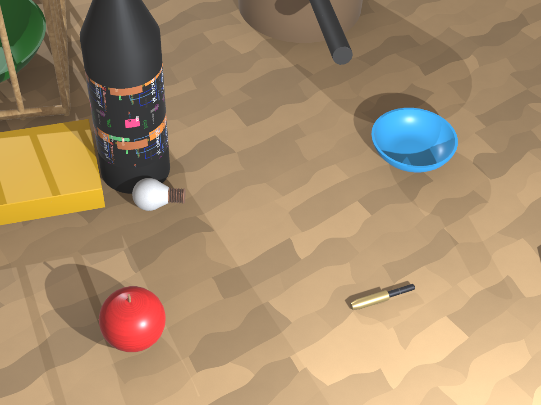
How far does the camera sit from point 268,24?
1142 mm.
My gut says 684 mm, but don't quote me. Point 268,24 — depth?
1142 mm.
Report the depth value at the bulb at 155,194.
930 mm.
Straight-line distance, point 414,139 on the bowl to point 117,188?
342 mm.
